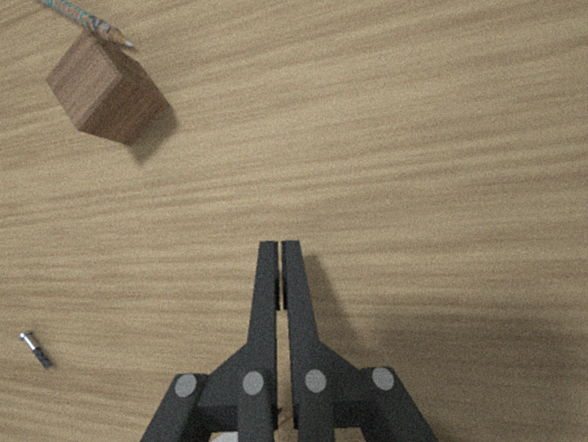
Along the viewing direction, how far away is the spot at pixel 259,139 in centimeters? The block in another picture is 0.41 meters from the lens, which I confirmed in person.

Around 12.3 cm

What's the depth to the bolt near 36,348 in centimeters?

Around 15.3 cm

